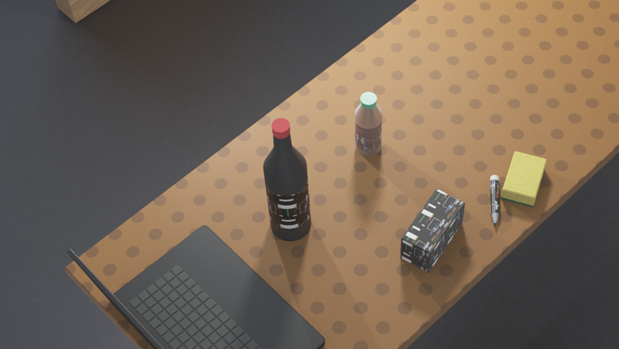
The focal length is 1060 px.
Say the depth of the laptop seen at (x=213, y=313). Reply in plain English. The camera is separated from the laptop seen at (x=213, y=313) by 1.87 m.
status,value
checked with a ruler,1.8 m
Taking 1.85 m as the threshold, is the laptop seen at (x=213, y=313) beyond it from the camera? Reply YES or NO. NO.
